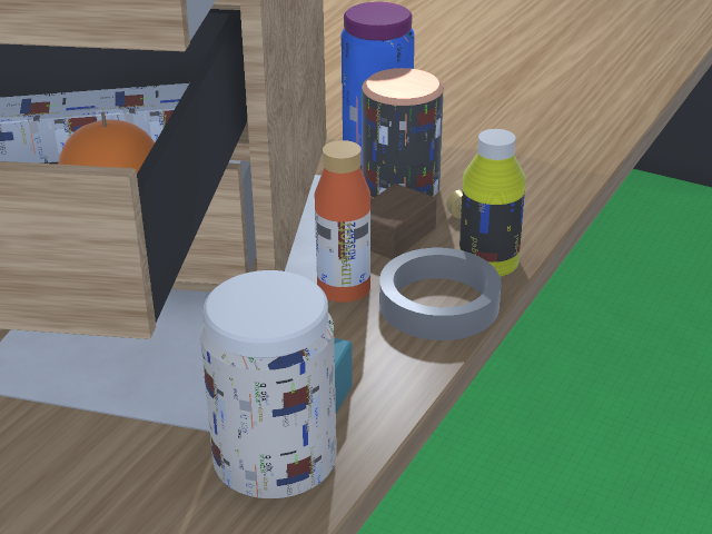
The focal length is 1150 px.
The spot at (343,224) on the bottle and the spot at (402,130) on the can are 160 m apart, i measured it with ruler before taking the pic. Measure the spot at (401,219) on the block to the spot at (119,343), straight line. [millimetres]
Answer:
262 mm
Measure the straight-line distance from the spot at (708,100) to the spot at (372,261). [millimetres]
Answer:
1508 mm
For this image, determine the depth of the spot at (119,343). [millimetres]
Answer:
902 mm
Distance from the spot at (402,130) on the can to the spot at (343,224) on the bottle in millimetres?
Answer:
I think there's been a mix-up: it looks like 160 mm, not 160 m.
